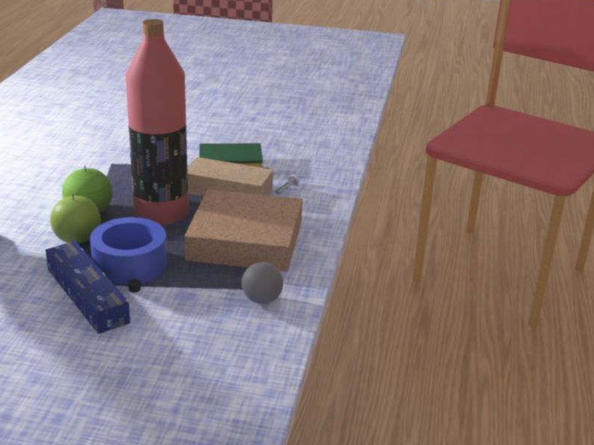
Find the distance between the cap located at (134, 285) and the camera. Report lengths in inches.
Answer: 48.5 inches
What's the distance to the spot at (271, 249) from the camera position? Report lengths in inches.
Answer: 50.5 inches
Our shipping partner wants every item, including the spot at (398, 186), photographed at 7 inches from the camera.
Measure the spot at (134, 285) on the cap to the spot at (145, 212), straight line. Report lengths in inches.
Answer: 7.6 inches
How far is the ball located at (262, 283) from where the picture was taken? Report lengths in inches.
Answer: 46.9 inches
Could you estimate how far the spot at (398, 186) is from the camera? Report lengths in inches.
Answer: 132.7 inches
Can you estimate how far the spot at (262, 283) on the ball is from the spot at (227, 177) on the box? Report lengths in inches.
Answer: 12.6 inches
